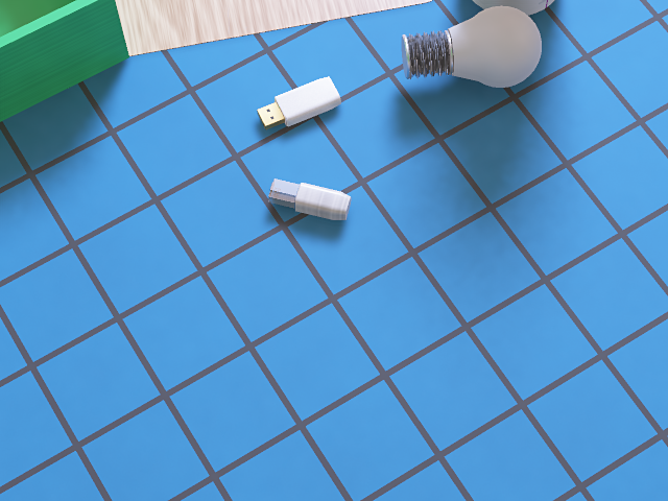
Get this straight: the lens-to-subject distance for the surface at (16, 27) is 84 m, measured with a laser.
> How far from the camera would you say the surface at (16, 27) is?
About 83.7 centimetres, going by the photo. Is 84 m a typo?
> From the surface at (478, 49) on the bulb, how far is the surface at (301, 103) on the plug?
10.3 centimetres.
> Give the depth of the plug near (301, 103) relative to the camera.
80.7 centimetres.
